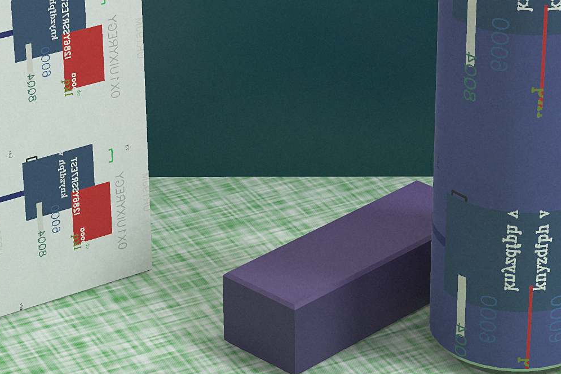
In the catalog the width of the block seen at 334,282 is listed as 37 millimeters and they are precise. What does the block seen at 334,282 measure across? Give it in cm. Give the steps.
Real size ≈ 3.7 cm (from the question)
There's nothing to calculate: the width is 3.7 cm.
